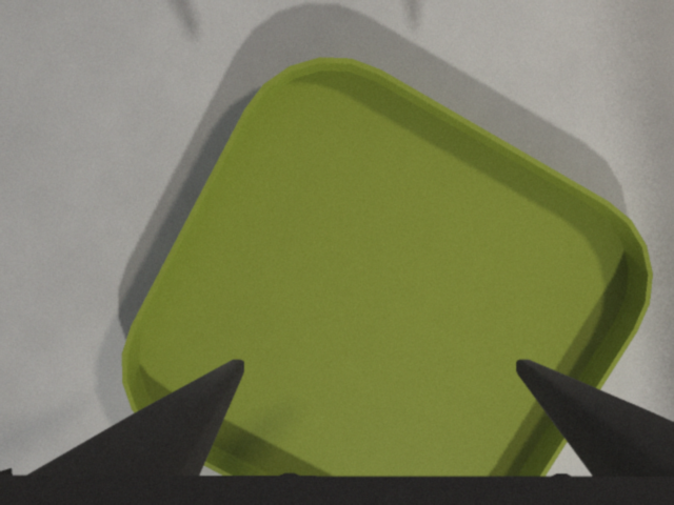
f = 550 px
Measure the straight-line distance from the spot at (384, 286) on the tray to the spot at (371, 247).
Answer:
Approximately 1.8 centimetres.
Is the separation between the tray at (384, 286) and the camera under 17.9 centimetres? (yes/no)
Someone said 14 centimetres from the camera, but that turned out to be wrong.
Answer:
No.
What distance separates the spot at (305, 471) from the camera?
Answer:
Approximately 24.4 centimetres.
